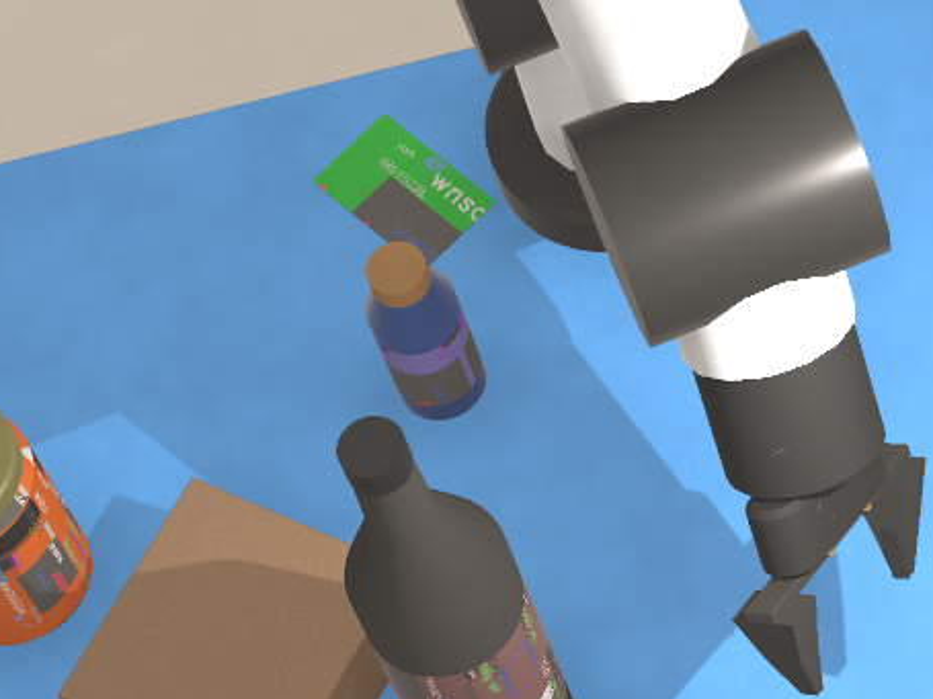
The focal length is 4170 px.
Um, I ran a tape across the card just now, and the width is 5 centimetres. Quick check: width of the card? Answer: 5 centimetres
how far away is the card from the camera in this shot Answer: 210 centimetres
